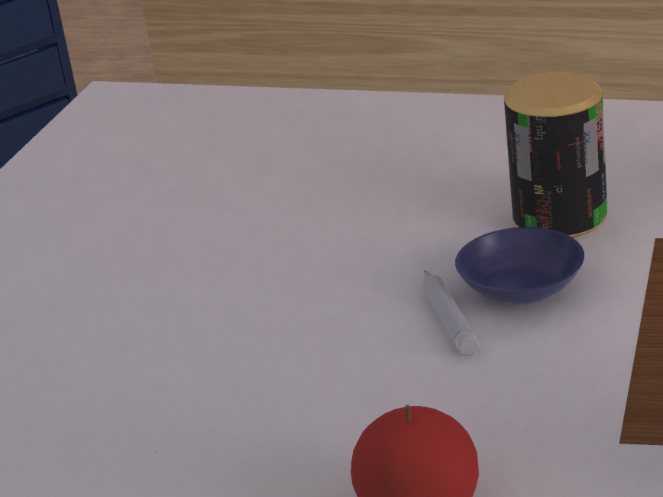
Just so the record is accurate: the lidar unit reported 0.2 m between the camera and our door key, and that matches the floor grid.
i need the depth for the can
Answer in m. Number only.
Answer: 1.3
